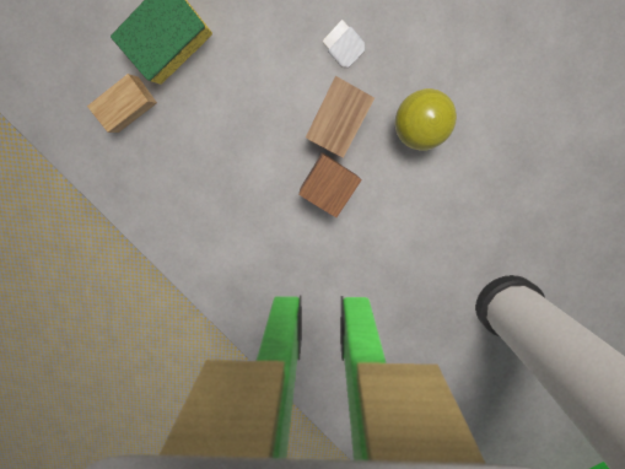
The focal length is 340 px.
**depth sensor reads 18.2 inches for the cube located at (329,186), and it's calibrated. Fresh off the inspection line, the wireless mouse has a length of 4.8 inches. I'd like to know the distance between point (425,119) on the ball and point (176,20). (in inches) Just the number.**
13.2

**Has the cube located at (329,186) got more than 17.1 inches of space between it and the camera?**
Yes

